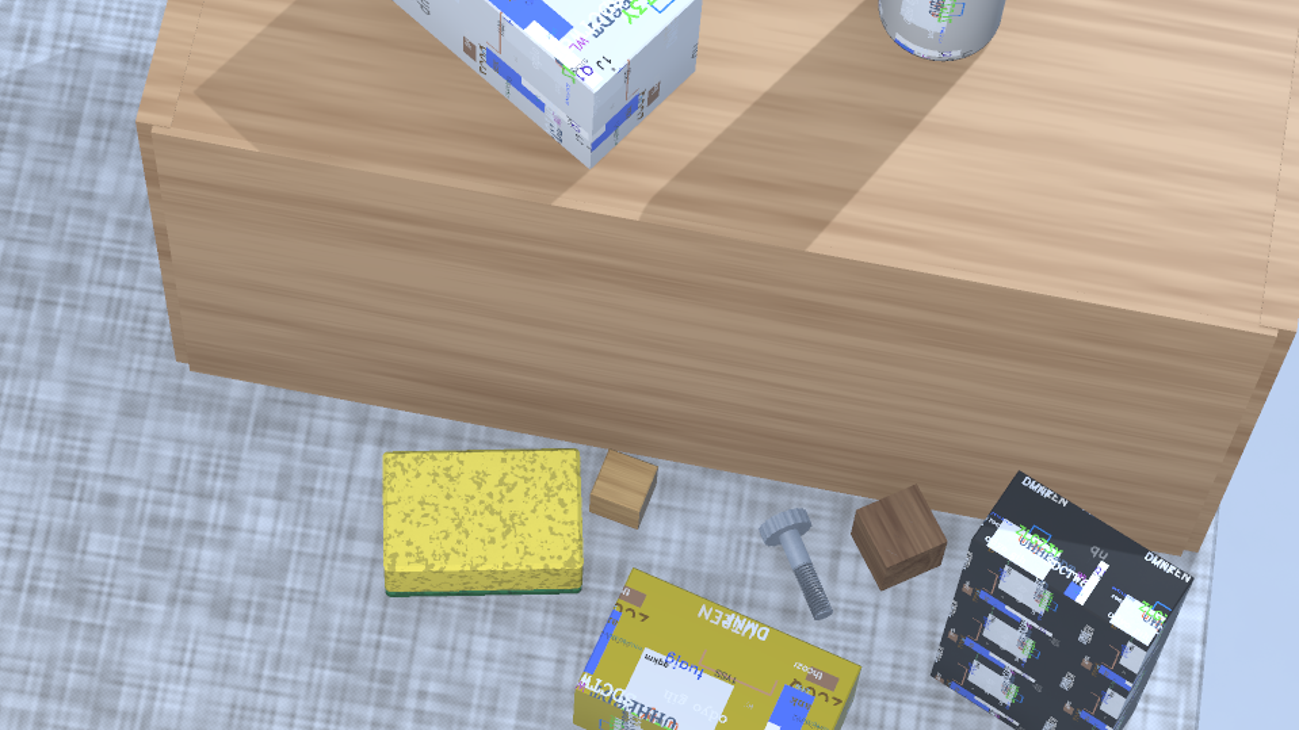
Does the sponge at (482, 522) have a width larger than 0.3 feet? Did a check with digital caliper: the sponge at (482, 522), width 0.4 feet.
yes

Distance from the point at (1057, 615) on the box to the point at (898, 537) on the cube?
0.7 feet

